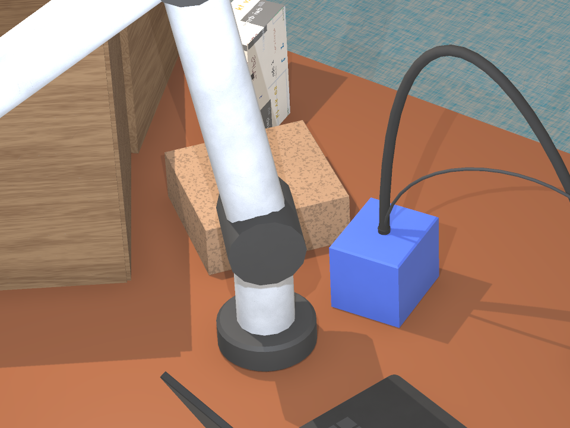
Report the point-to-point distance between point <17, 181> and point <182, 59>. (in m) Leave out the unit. 0.33
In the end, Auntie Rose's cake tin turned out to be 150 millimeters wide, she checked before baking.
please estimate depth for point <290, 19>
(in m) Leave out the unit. 4.65
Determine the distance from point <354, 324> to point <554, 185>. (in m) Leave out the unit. 0.34
